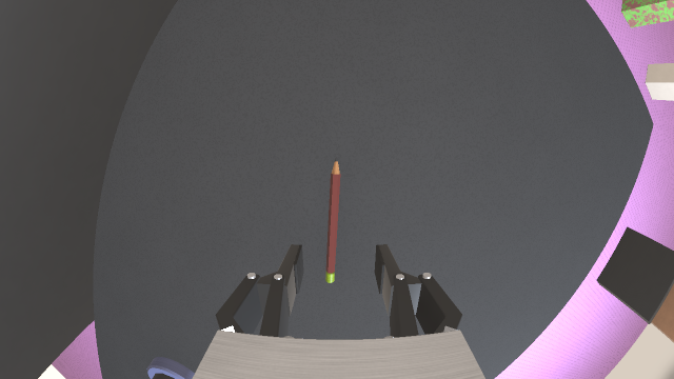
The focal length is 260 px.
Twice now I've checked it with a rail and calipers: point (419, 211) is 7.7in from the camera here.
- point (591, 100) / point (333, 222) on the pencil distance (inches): 11.4
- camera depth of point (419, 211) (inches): 7.7
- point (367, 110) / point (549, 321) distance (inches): 13.8
